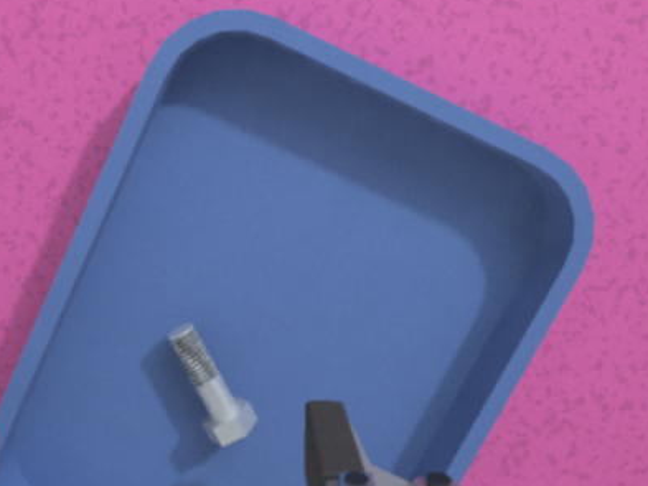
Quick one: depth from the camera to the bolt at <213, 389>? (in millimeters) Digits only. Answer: 186
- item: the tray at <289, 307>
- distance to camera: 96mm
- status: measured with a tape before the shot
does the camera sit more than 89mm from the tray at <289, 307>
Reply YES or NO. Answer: YES.
